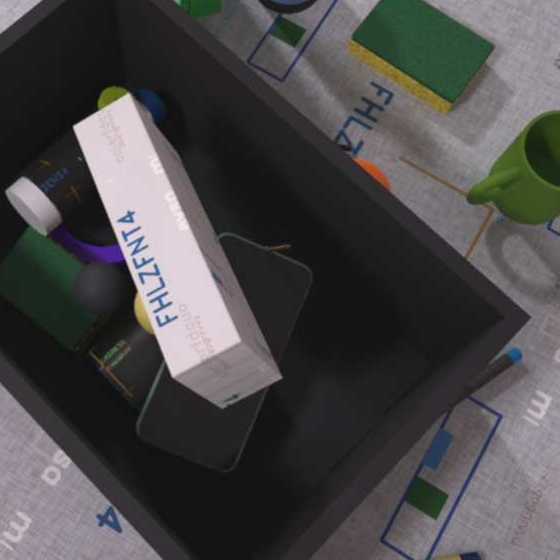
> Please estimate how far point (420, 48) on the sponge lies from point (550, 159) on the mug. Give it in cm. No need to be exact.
15 cm
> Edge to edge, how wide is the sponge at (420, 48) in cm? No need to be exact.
7 cm
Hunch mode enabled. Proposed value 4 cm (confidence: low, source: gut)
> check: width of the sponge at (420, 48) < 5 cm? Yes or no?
no
